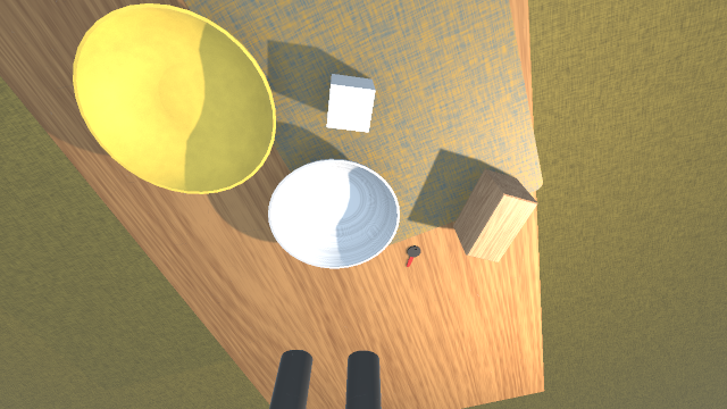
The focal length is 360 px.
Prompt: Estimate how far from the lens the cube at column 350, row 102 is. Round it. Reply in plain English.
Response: Maybe 37 cm.

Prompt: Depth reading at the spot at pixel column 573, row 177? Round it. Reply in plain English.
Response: The spot at pixel column 573, row 177 sits about 145 cm away.

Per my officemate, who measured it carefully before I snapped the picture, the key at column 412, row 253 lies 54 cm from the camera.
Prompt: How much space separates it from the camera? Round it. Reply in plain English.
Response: You said it's 54 cm.

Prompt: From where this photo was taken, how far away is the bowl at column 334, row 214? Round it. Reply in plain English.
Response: The depth is 49 cm.

